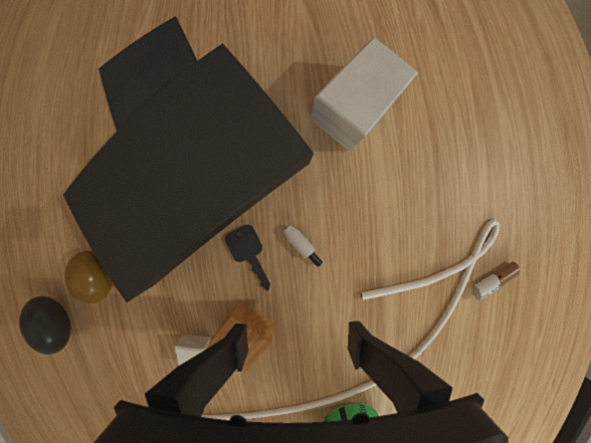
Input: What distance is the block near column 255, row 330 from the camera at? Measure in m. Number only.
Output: 0.166
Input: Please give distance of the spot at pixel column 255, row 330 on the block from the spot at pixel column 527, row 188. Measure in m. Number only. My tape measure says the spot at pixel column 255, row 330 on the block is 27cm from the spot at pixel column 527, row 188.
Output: 0.27
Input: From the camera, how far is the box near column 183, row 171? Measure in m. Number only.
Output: 0.146
